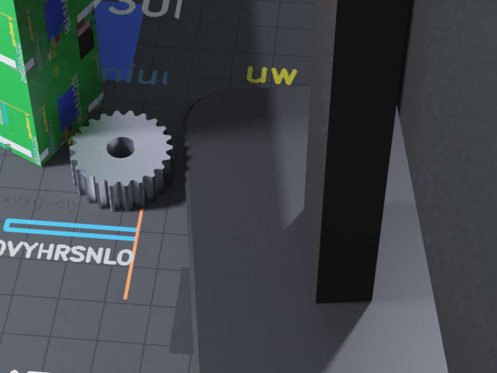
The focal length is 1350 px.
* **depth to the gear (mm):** 637
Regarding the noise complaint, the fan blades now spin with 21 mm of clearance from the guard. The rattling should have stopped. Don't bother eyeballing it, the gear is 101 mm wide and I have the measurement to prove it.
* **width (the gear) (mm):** 101
